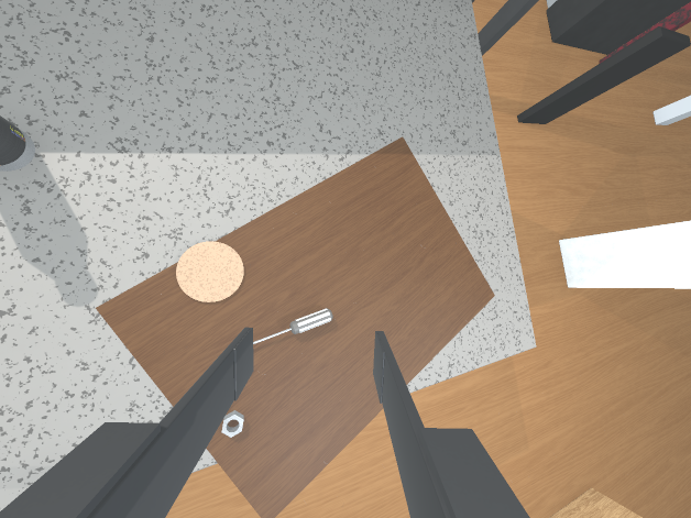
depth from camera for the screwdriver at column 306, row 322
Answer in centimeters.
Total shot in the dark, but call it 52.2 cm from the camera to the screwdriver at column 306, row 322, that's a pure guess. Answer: 40.1 cm
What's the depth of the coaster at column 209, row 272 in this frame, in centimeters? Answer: 37.7 cm
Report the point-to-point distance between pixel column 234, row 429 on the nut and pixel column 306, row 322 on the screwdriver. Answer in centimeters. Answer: 17.2 cm
